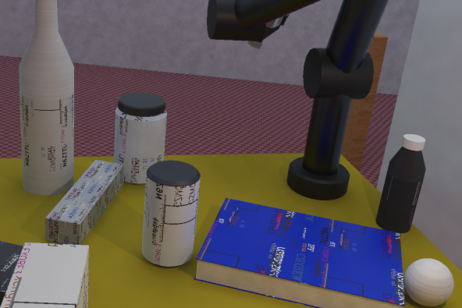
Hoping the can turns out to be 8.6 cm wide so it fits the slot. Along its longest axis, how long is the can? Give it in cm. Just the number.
13.3

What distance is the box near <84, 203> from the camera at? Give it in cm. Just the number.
83

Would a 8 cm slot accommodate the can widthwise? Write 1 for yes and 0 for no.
1

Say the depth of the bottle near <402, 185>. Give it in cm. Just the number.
87.3

